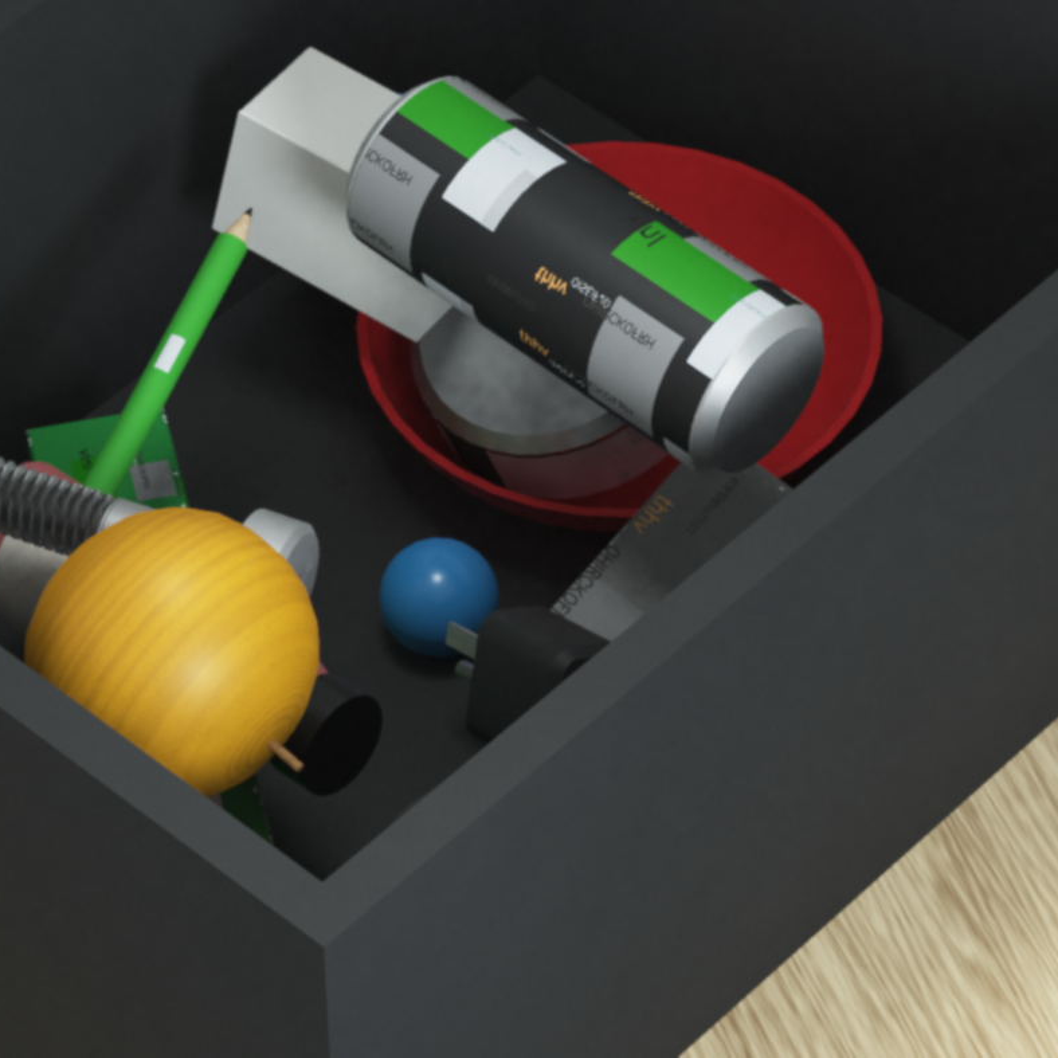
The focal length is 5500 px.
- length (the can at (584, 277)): 0.14m.
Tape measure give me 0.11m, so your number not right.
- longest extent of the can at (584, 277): 0.11m.
